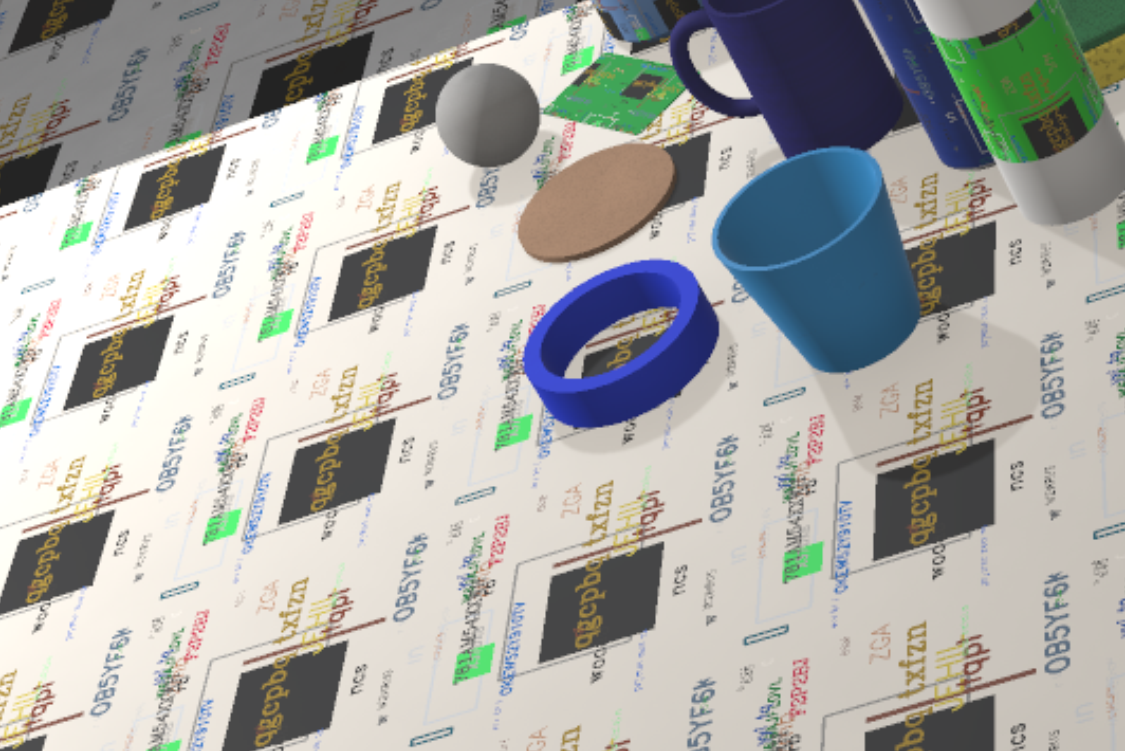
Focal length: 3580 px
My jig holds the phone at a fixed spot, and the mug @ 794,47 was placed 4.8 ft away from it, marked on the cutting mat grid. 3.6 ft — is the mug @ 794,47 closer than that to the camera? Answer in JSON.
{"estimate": false}
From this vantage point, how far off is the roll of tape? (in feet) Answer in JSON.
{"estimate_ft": 4.6}
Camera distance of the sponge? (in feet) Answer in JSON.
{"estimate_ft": 4.8}
